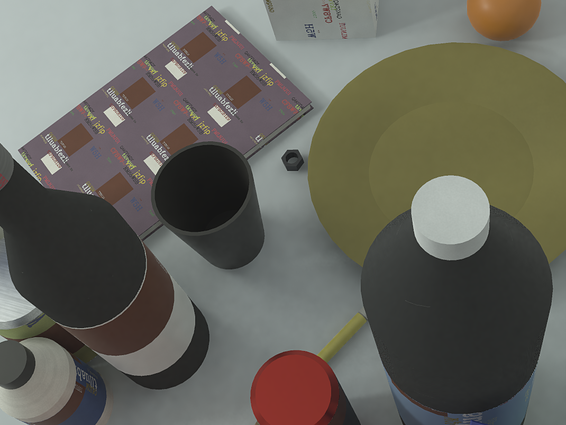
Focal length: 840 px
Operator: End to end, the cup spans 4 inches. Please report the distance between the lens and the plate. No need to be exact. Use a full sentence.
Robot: The plate is at a depth of 27 inches.
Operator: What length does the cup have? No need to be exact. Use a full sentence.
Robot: The span of the cup along its longest direction is 4 inches.
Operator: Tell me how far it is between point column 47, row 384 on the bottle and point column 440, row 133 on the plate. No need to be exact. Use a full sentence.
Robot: Between point column 47, row 384 on the bottle and point column 440, row 133 on the plate, the distance is 14 inches.
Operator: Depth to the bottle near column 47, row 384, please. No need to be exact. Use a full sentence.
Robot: Along the camera's viewing axis, the bottle near column 47, row 384 is 22 inches out.
